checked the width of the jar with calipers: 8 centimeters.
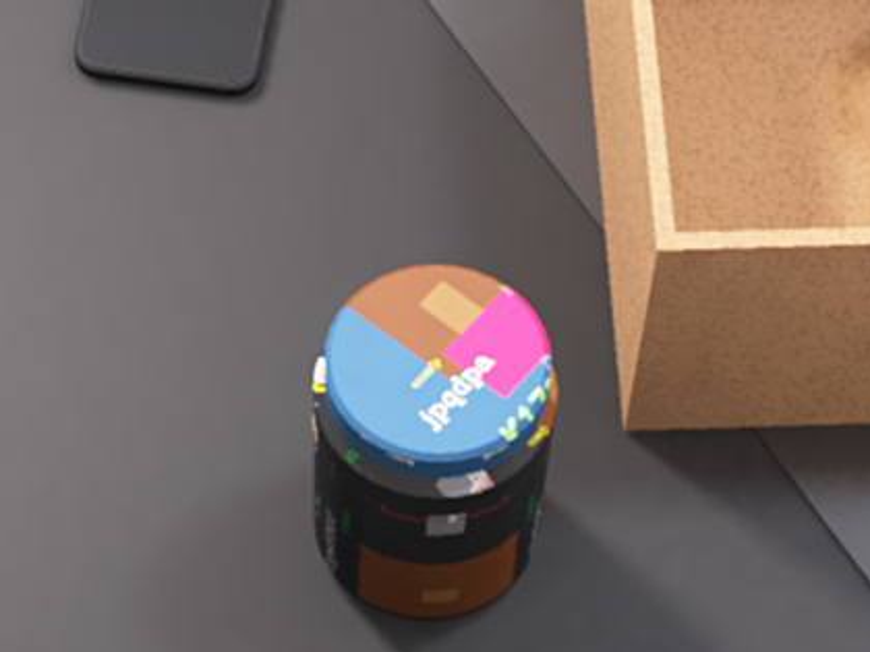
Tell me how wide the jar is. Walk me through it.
True size ≈ 8.0 cm (from the question)
Answer: 8.0 cm
